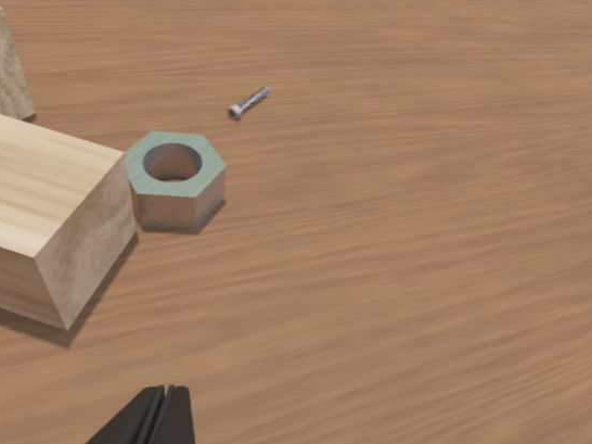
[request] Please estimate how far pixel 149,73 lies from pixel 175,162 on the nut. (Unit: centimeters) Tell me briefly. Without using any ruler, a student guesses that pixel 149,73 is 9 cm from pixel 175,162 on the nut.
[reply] Somewhere around 7.5 cm.
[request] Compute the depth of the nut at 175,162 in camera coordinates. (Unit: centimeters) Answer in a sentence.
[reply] It's about 15.9 cm away.
